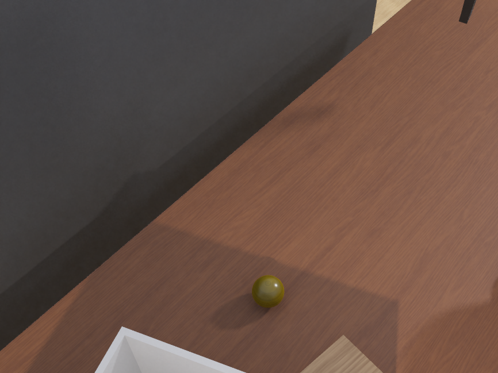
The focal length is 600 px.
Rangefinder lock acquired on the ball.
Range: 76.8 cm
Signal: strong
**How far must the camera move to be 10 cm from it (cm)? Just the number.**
66.8

